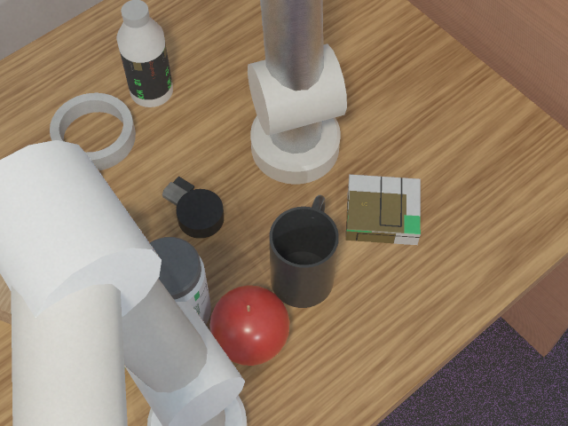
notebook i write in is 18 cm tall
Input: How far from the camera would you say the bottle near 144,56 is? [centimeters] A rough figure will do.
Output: 99 cm
